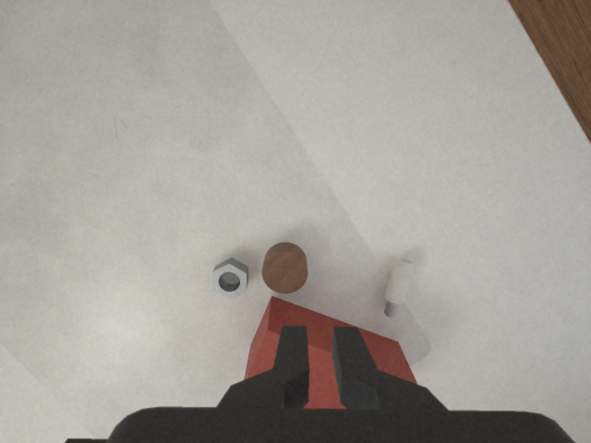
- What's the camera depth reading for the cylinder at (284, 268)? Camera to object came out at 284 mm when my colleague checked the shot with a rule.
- 284 mm
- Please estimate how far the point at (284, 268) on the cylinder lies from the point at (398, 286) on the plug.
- 91 mm
